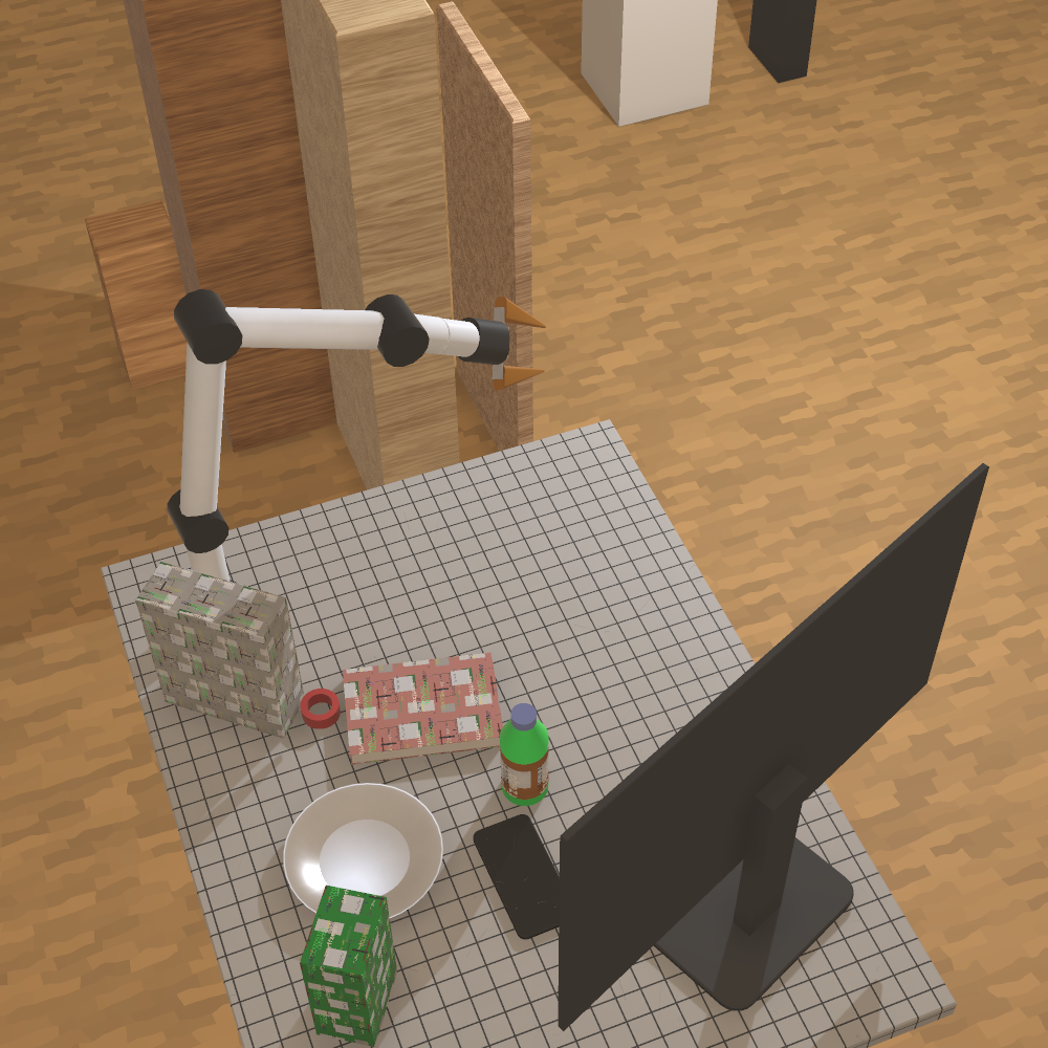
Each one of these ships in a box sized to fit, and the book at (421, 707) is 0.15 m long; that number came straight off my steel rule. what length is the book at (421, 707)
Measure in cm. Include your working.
Actual span ≈ 15.0 cm (your figure)
So the length is 15.0 cm.
